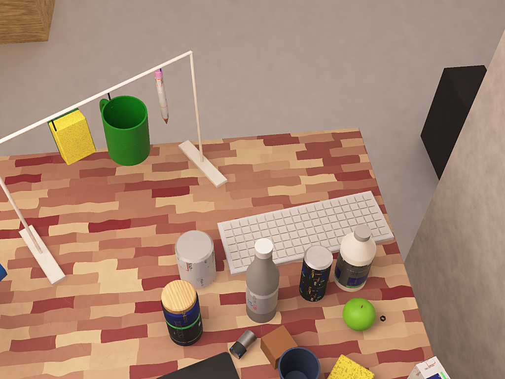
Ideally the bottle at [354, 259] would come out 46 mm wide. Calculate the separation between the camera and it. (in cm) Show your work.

Actual size ≈ 6.4 cm
Edge pixels: (339, 252), (371, 263)
Size in the image = √((371 − 339)² + (263 − 252)²) = 34 px
Focal length ≈ 550 px
Depth = focal length × actual size ÷ size in the image = 550 × 6.4 ÷ 34 = 103.5 cm
